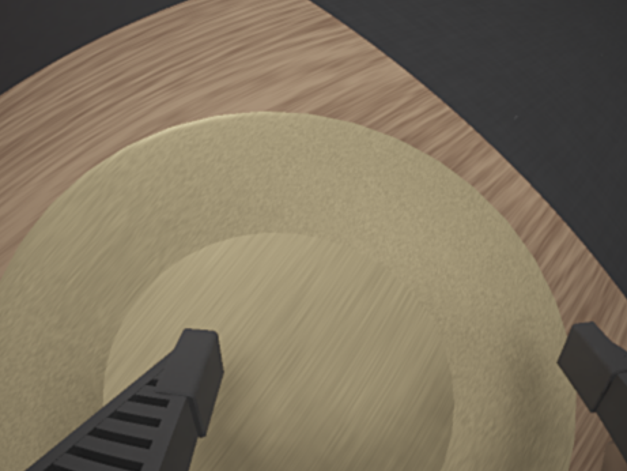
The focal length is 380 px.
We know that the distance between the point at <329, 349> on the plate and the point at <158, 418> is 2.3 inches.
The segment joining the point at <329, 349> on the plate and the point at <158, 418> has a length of 2.3 inches.
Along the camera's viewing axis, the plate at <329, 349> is 4.2 inches out.
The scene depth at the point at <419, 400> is 4 inches.
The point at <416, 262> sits 4.6 inches from the camera.
